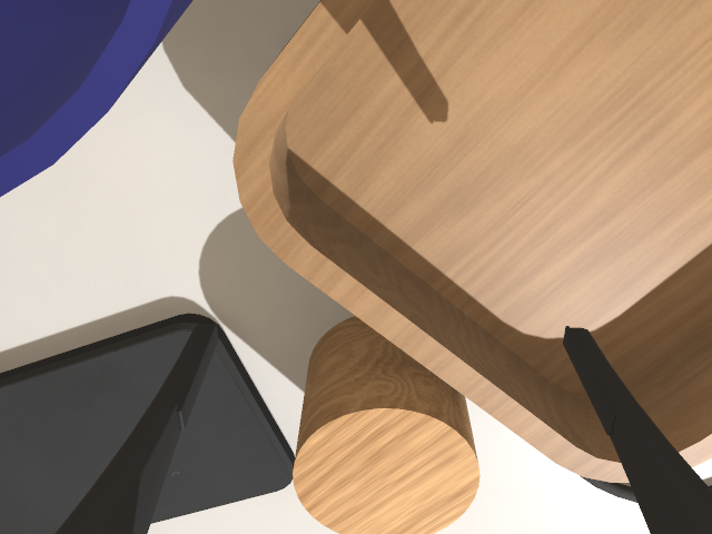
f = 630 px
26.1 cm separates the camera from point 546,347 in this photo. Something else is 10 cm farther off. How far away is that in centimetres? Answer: 36.1
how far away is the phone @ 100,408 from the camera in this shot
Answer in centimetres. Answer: 27.3
